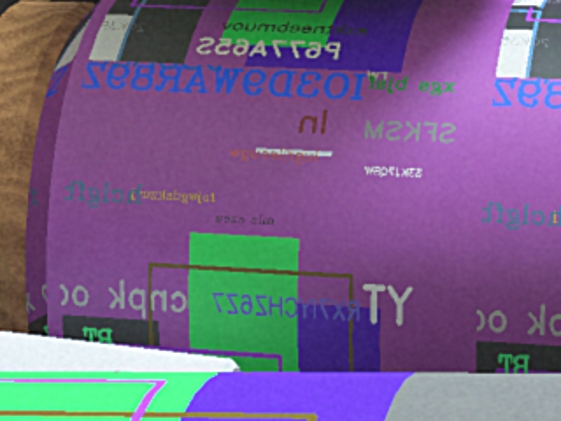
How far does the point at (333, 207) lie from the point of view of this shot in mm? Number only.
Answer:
359
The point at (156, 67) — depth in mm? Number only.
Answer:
374
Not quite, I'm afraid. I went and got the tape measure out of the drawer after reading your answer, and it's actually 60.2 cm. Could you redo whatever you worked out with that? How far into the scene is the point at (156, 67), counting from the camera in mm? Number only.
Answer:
602
